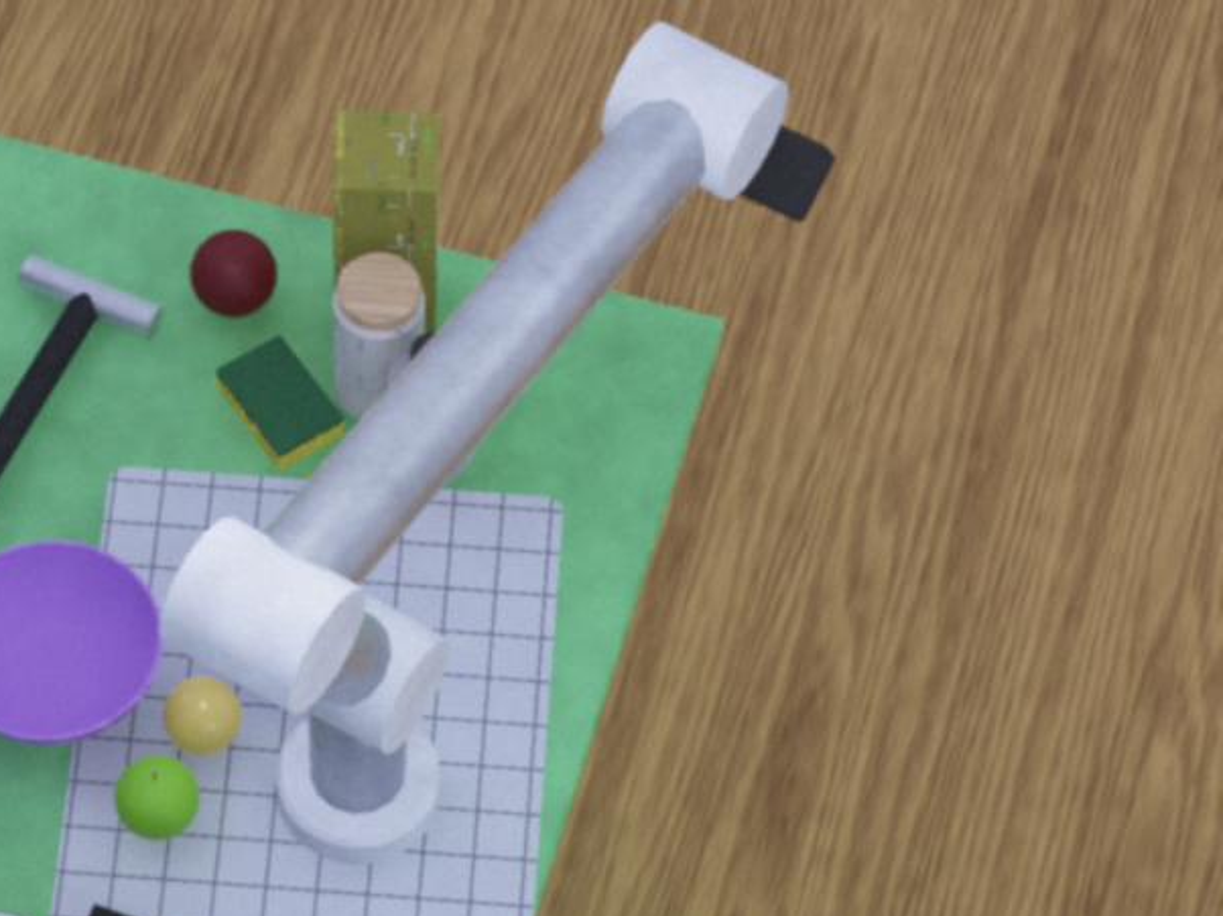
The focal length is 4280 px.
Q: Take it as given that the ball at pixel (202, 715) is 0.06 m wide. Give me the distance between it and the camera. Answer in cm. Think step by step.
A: True span = 6.0 cm (as stated)
Edges: (163, 715), (240, 715)
Apparent span = 240 − 163 = 77 px
Distance from the camera = focal length × true span ÷ apparent span = 4280 × 6.0 ÷ 77 = 333.5 cm
